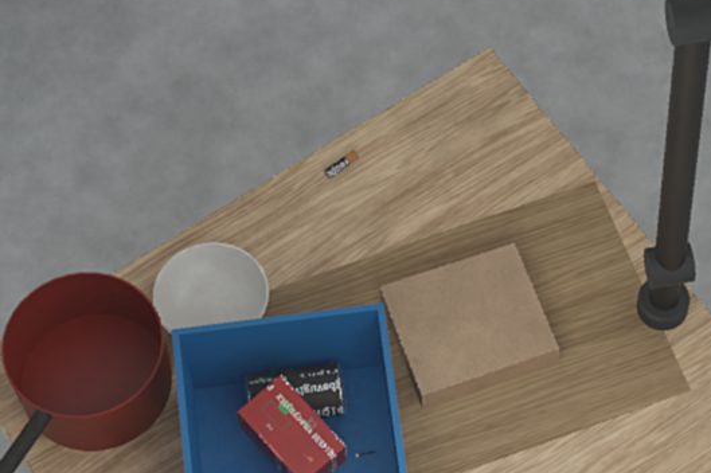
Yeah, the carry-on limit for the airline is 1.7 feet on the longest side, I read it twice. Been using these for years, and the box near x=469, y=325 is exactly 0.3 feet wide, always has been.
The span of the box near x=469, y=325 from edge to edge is 0.3 feet.
